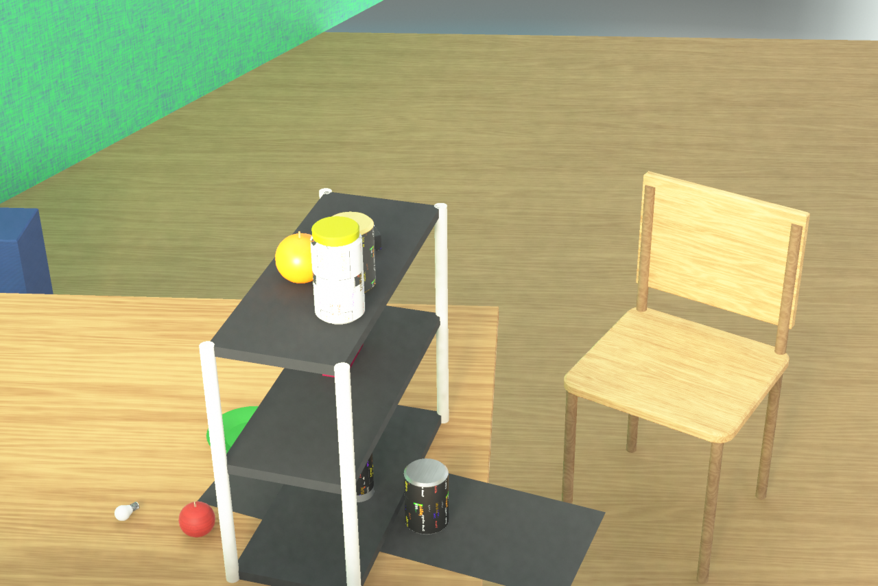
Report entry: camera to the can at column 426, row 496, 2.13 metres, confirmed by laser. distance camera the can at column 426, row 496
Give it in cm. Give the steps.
Depth = 213.0 cm (as stated)
So the depth is 213.0 cm.
